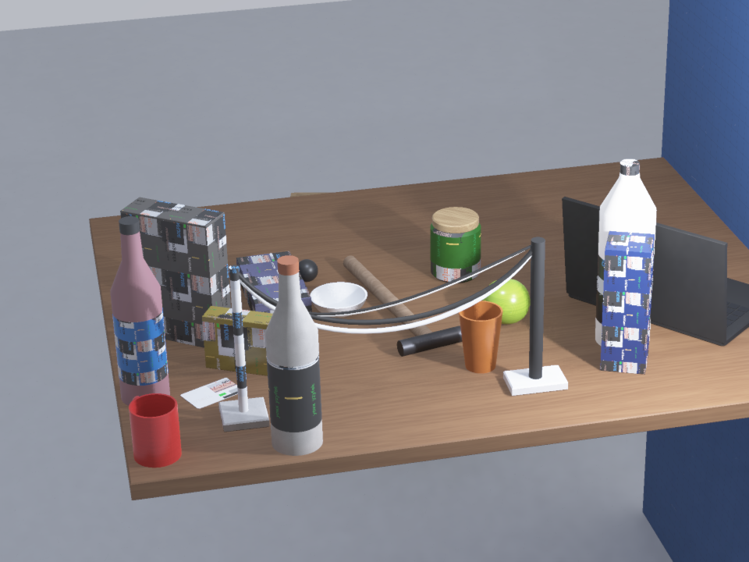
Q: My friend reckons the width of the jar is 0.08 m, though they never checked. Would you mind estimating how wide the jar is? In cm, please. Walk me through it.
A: Depth ~ 305.3 cm
Edges: (431, 244), (480, 244)
Size in the image = 480 - 431 = 49 px
Focal length ~ 1770 px
Real size = depth * size in the image / focal length = 305.3 * 49 / 1770 = 8.5 cm
